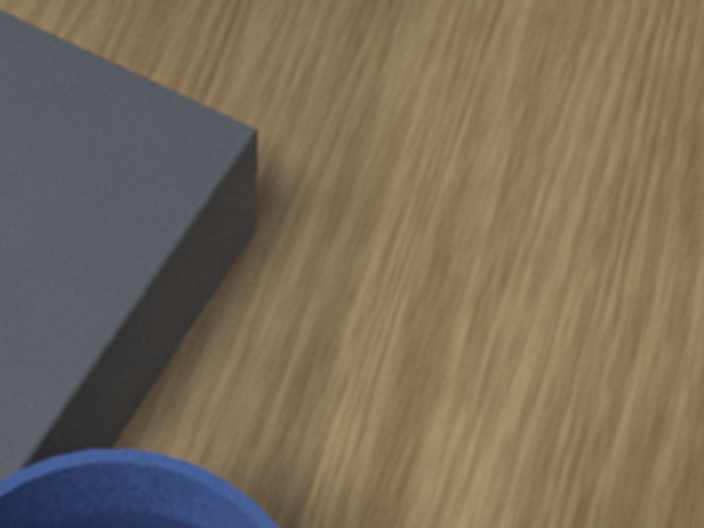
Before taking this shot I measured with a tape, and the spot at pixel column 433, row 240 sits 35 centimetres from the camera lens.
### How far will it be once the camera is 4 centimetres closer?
31 centimetres

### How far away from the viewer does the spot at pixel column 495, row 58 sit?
approx. 39 centimetres

